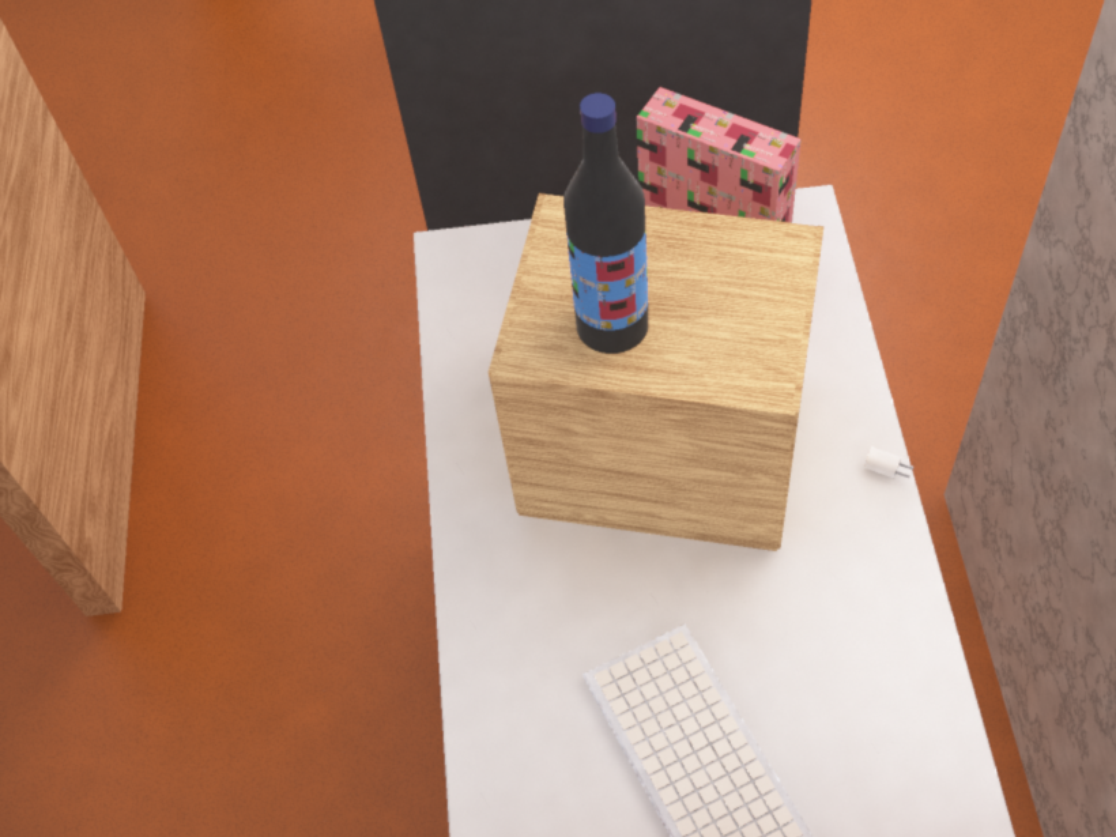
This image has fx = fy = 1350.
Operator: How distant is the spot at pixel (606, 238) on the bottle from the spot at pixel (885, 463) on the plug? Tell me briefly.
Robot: Straight line: 0.54 m.
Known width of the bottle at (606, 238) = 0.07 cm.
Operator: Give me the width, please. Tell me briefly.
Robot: It looks closer to 0.07 m, so I'd double-check that 0.07 cm.
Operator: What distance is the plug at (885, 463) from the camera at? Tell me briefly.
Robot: It's 1.63 m away.
